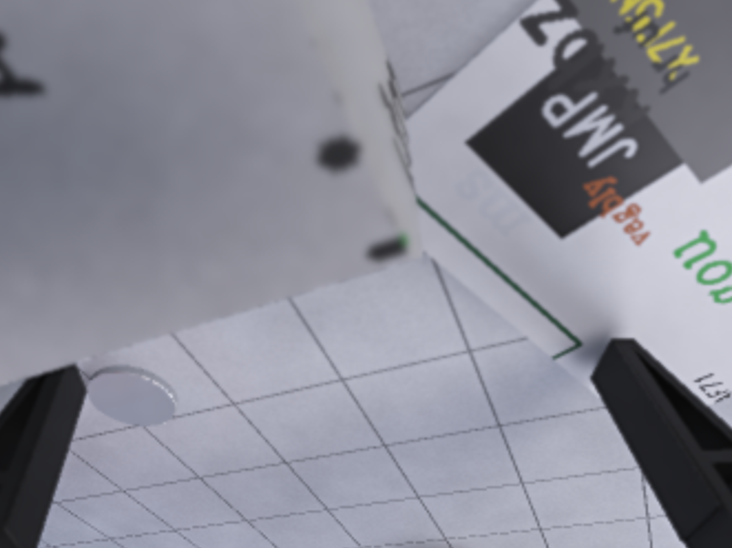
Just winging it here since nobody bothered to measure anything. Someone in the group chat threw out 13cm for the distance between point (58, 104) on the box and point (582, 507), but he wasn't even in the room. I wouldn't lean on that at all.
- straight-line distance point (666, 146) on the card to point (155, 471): 13.1cm
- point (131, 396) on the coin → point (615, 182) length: 9.9cm
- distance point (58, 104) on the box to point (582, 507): 15cm
